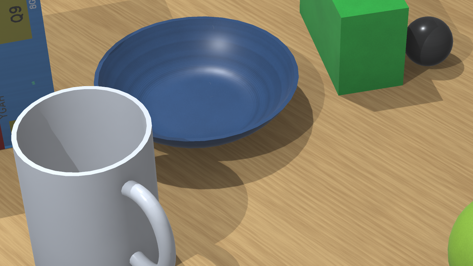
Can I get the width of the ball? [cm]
3.4

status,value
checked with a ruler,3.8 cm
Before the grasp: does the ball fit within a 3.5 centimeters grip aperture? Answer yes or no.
no

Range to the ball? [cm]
99

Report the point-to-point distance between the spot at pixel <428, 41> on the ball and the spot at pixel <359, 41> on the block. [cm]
6.6

